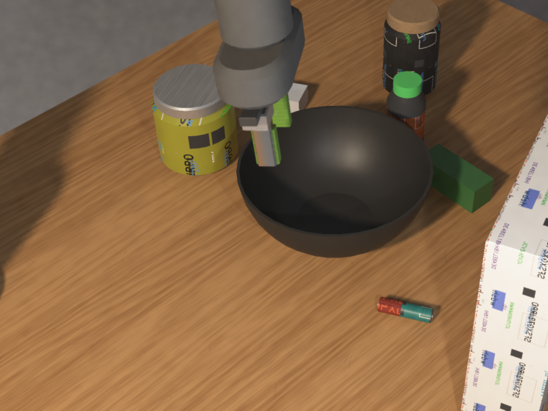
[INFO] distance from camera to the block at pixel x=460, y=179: 991 mm
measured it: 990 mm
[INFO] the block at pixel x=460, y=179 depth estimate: 990 mm
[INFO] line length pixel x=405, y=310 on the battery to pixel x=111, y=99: 477 mm
